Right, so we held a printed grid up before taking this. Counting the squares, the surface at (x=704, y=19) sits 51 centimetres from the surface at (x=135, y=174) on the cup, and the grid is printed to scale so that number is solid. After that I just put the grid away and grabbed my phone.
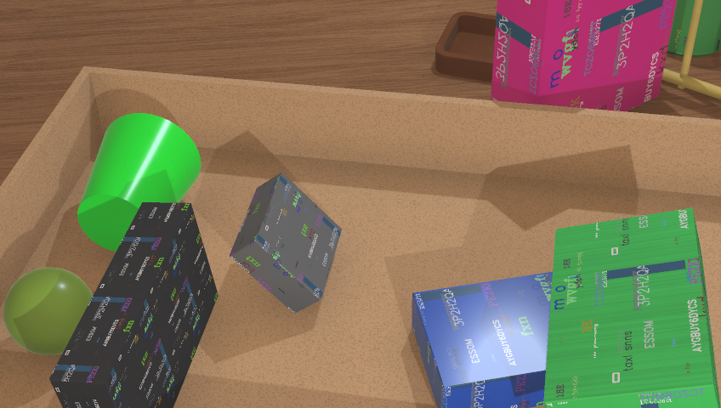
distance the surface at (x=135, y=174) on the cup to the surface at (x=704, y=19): 51 centimetres.
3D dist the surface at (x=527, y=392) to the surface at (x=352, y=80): 39 centimetres.
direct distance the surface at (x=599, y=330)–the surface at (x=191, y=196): 36 centimetres.
